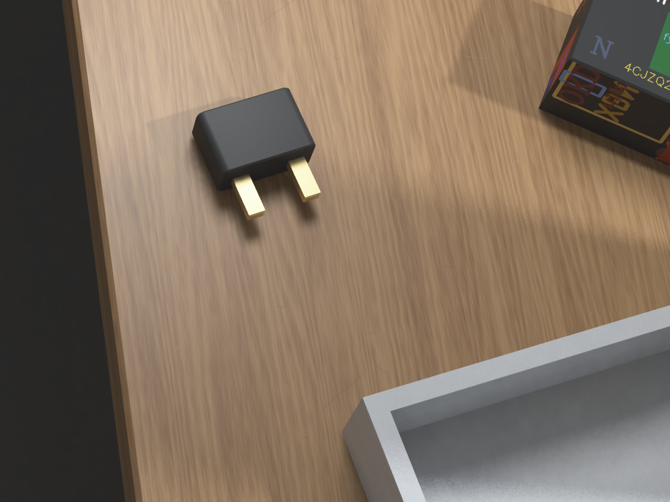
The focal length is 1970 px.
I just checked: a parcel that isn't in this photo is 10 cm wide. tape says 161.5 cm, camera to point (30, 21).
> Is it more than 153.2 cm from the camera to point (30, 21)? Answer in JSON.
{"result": true}
